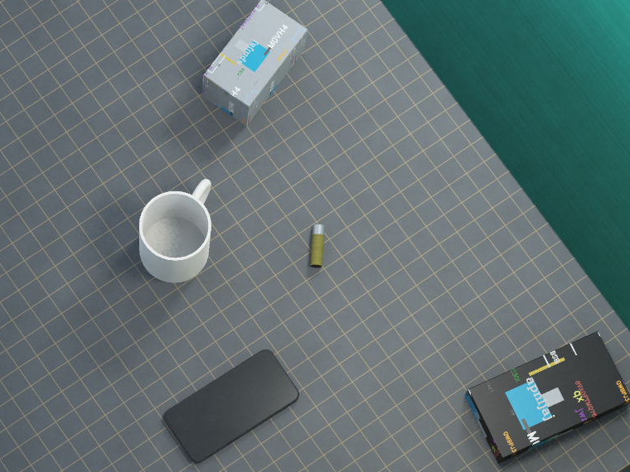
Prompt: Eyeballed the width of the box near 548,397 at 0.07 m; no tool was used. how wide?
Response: 0.09 m

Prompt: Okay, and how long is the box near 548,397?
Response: 0.17 m

